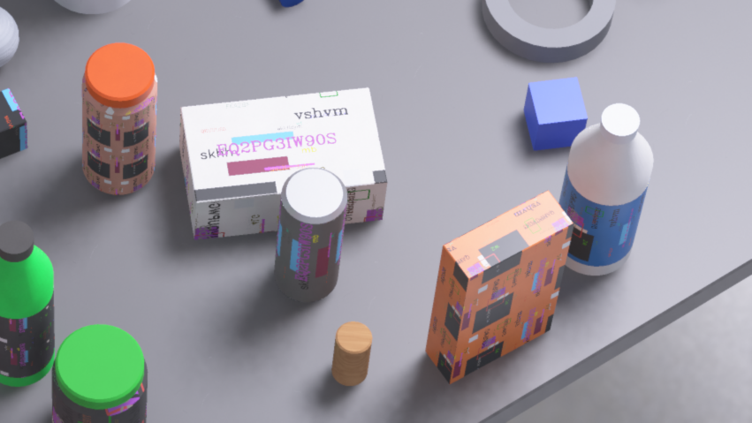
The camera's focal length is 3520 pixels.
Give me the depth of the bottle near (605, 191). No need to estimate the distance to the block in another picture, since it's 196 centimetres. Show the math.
True size ≈ 6.6 cm
Opposite edges: (563, 179), (644, 199)
Size in the image = √((644 - 563)² + (199 - 179)²) = 83 px
Distance from the camera = focal length × true size / size in the image = 3520 × 6.6 / 83 = 279.9 cm
